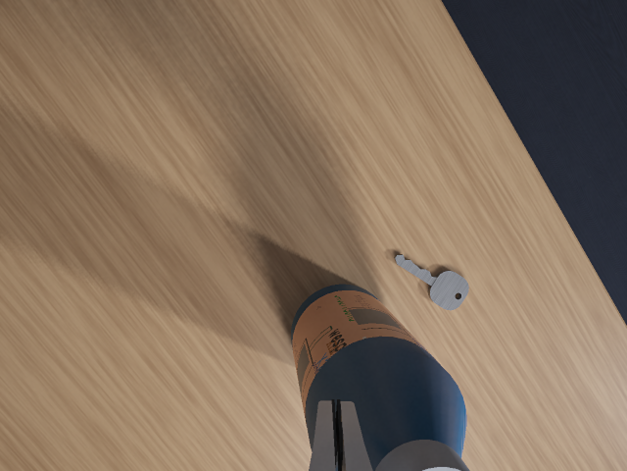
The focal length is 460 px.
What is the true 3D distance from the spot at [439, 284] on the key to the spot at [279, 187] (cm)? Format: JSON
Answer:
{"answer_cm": 10.8}
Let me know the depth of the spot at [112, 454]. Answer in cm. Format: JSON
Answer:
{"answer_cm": 26.4}
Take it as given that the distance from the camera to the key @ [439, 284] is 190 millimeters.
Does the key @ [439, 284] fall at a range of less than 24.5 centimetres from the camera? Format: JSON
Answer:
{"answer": true}
